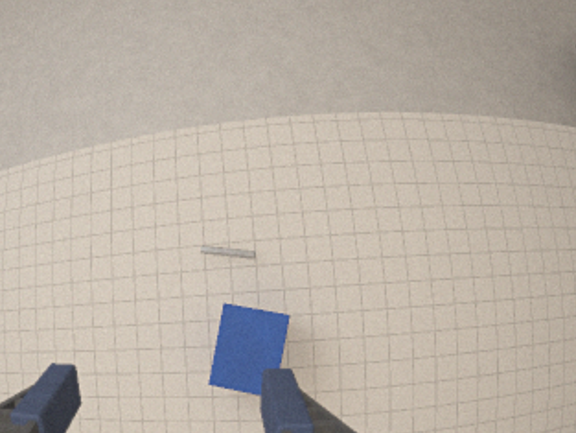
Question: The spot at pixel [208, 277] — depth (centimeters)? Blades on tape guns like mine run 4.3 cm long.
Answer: Around 42.4 cm.

